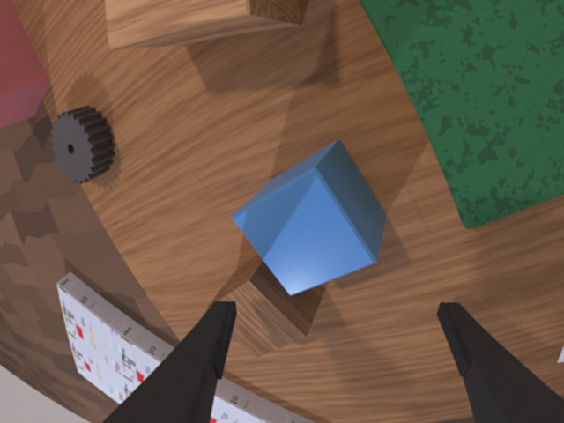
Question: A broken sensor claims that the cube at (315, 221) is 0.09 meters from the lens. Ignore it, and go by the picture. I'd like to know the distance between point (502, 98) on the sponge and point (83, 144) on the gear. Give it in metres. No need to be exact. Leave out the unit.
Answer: 0.19

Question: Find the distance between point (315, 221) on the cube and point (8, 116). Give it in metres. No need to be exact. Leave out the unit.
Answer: 0.21

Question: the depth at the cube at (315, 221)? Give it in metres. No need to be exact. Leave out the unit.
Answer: 0.11

